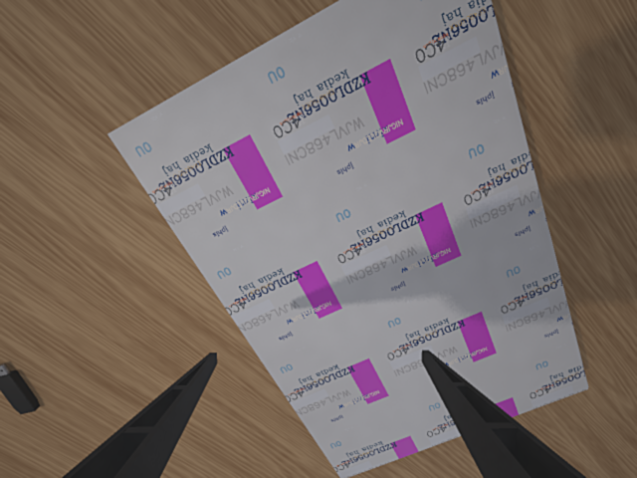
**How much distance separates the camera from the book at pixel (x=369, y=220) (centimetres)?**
about 13.9 centimetres

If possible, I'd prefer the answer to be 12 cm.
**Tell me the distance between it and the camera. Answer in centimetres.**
about 13.9 centimetres

